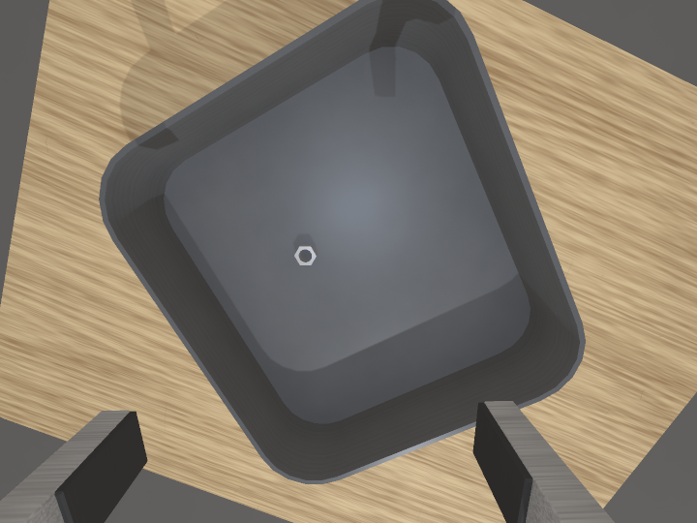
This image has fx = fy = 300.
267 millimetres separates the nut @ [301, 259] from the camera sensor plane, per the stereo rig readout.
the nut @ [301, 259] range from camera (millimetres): 267
